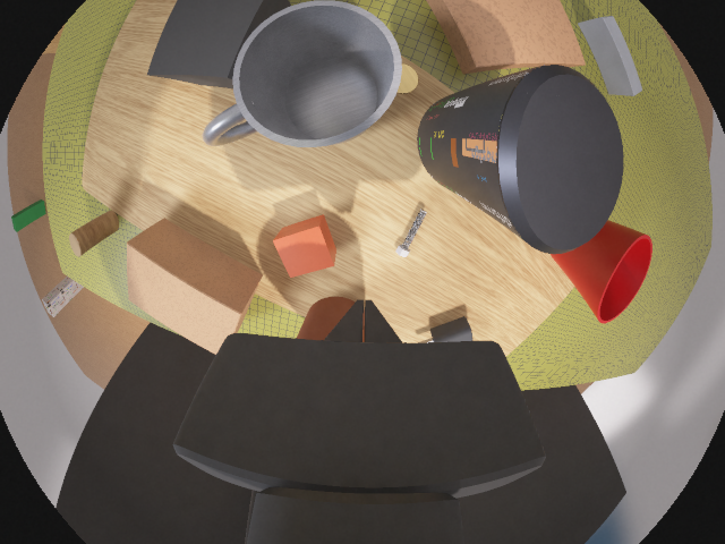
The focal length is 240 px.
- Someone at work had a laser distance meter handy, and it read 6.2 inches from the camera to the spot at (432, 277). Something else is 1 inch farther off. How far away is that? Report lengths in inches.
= 7.2
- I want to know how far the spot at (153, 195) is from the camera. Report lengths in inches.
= 4.6
